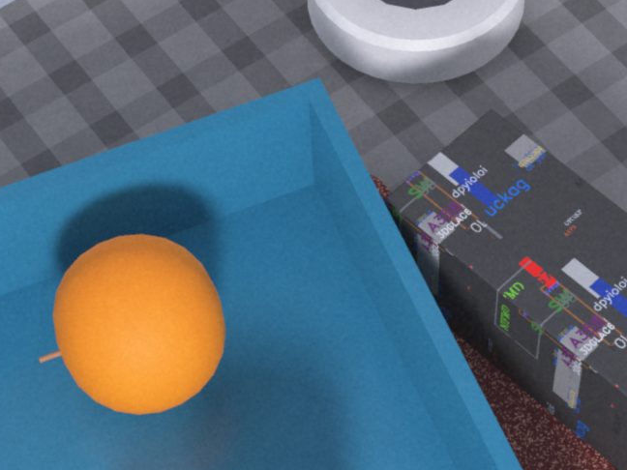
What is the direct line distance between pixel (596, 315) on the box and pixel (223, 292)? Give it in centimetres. ~19.3 centimetres
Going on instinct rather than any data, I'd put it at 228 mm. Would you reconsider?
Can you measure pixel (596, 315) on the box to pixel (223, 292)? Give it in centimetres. ~19.3 centimetres
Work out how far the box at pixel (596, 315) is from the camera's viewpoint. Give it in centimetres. ~89.9 centimetres
